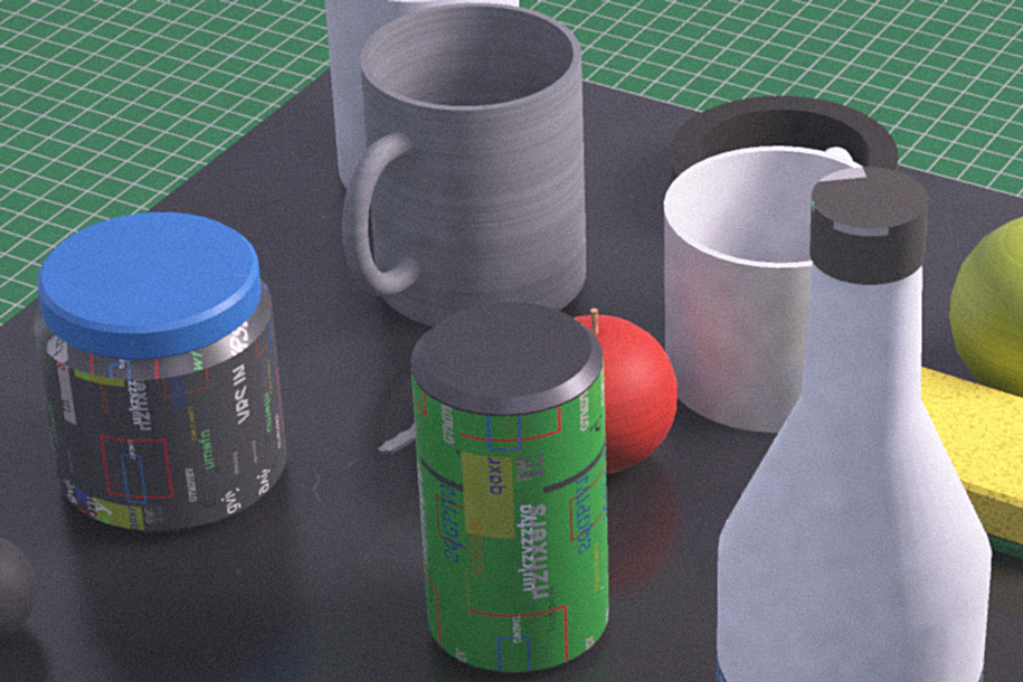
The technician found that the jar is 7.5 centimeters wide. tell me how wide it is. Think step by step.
True size ≈ 7.5 cm (as stated)
Answer: 7.5 cm
